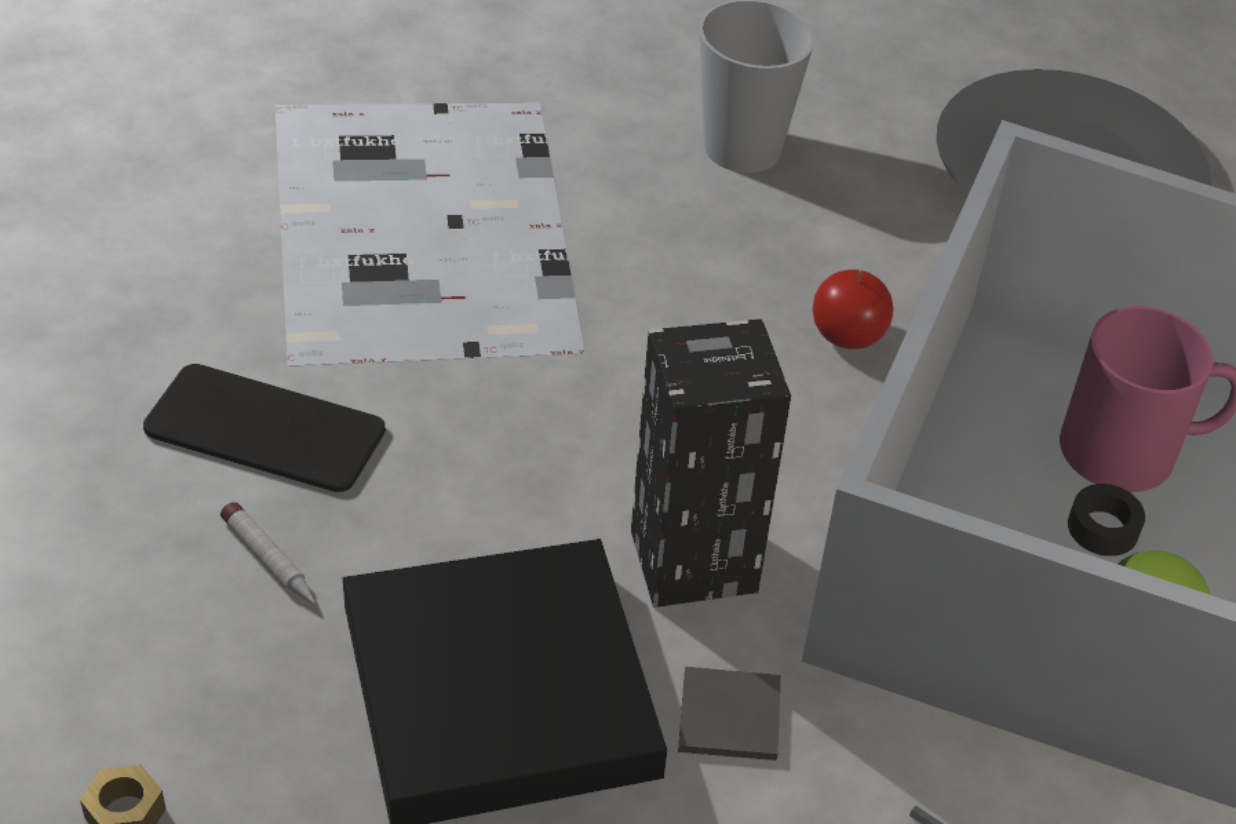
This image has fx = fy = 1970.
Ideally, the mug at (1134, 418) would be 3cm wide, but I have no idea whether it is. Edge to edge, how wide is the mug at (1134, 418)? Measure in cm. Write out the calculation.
Depth ~ 143.6 cm
Edge pixels: (1068, 461), (1200, 334)
Size in the image = sqrt((1200 - 1068)**2 + (461 - 334)**2) = 183 px
Actual size = depth * size in the image / focal length = 143.6 * 183 / 1970 = 13.3 cm
